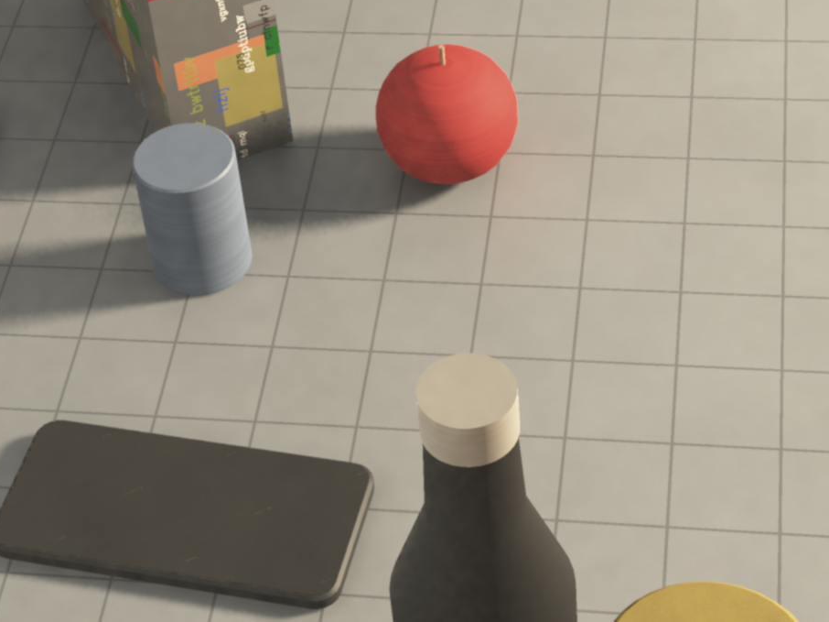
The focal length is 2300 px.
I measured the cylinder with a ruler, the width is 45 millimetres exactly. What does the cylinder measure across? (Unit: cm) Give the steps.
True size = 4.5 cm (from the question)
So the width is 4.5 cm.
